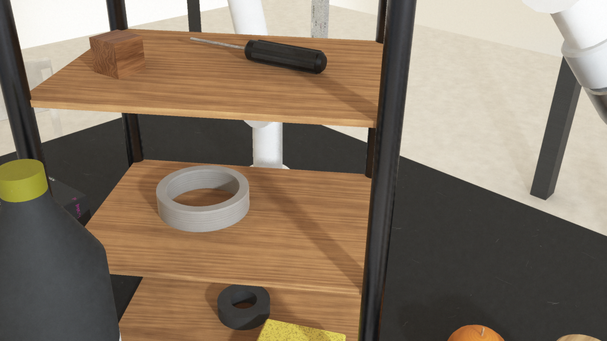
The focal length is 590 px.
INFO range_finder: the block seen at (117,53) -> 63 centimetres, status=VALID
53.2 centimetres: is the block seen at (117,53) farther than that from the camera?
yes
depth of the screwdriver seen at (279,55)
The distance from the camera to the screwdriver seen at (279,55) is 67.1 centimetres.
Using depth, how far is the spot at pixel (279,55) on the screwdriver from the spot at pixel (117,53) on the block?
The straight-line distance between the spot at pixel (279,55) on the screwdriver and the spot at pixel (117,53) on the block is 17.7 centimetres.
